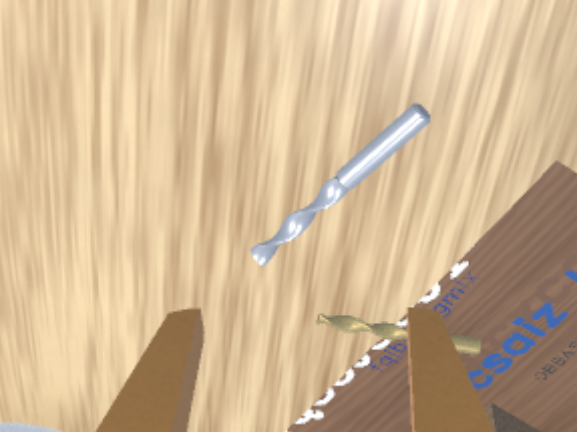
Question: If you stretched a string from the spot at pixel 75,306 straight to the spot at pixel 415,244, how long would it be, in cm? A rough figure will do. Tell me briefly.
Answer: approx 17 centimetres

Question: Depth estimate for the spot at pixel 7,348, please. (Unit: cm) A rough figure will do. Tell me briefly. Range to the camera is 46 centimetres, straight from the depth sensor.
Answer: It's 46 centimetres away.

